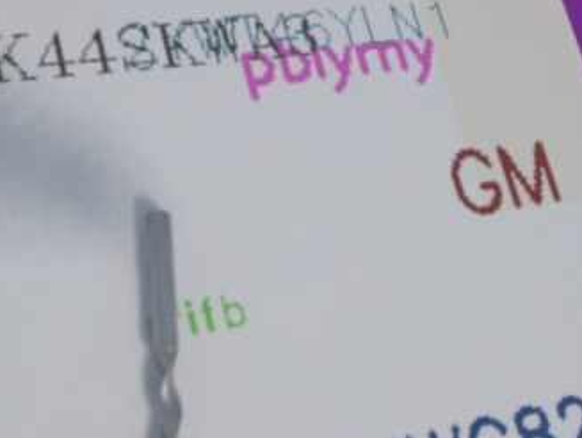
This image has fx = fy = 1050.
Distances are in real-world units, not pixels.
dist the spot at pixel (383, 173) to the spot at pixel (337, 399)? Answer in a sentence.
That's roughly 0.048 m.
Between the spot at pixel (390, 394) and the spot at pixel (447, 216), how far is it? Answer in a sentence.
They're about 0.04 m apart.
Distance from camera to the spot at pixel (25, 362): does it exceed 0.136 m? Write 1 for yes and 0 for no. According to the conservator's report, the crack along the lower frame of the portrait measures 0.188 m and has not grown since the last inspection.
1
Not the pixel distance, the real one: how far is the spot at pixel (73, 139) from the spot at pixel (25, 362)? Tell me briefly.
roughly 0.043 m
